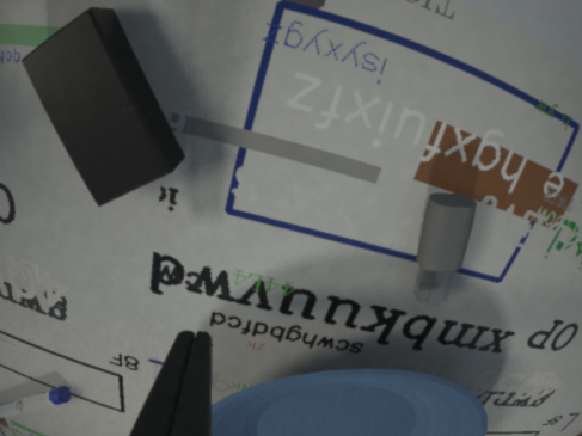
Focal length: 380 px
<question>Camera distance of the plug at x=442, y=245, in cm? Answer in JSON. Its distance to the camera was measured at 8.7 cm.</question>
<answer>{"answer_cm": 8.7}</answer>
